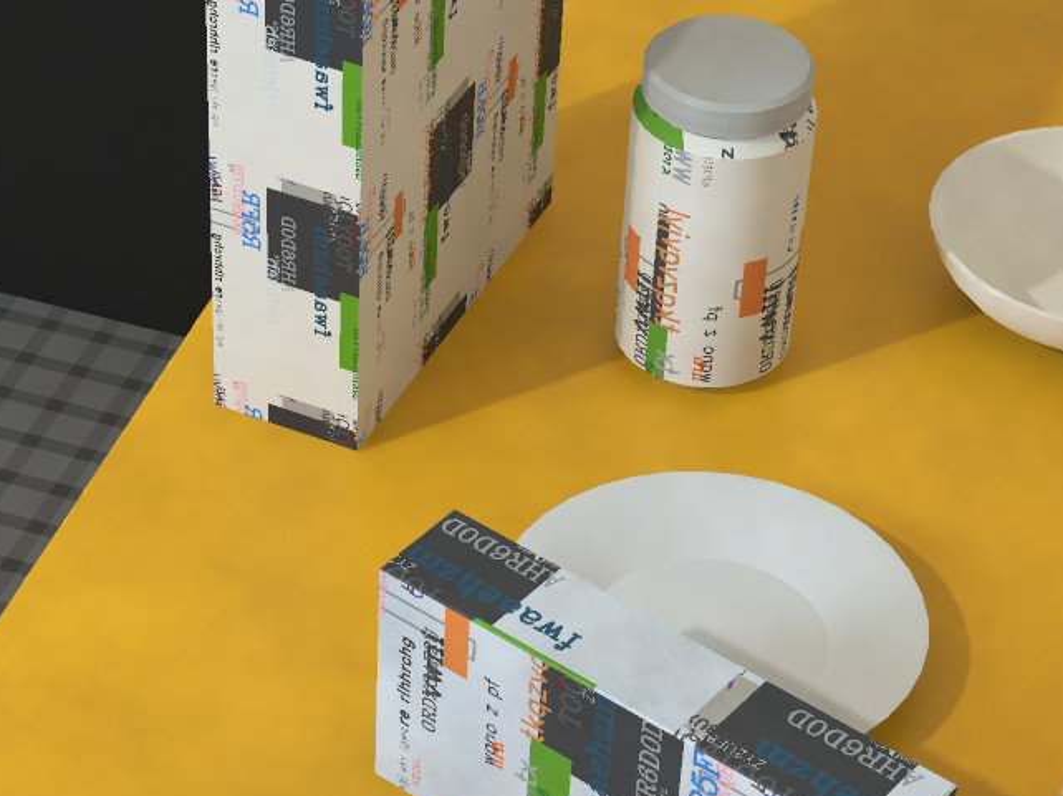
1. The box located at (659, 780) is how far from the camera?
1030 mm
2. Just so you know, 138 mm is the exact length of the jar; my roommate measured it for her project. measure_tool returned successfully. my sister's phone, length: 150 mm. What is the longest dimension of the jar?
138 mm
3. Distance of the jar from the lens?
1212 mm
